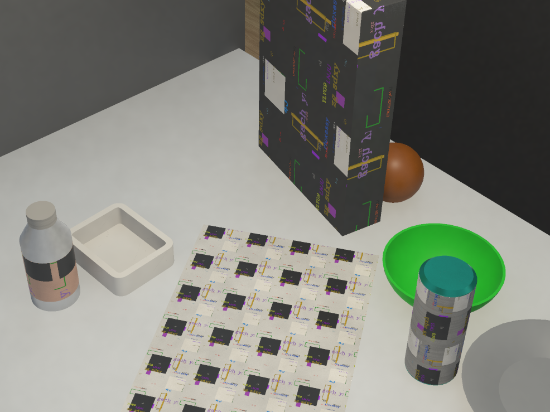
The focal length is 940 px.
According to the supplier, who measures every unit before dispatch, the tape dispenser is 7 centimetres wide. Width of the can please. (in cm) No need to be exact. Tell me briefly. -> 5 centimetres
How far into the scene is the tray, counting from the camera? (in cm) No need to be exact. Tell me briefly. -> Roughly 108 centimetres.
